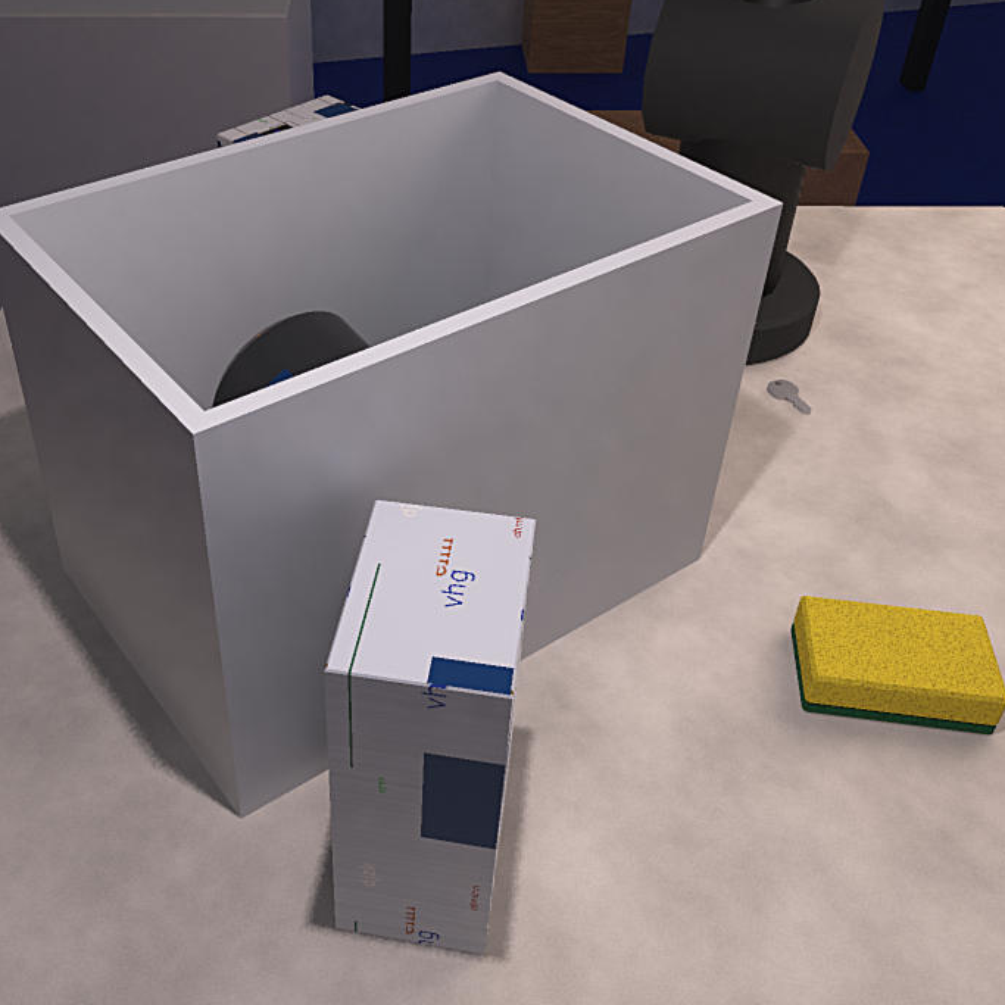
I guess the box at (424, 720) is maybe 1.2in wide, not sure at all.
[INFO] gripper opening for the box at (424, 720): 2.5in
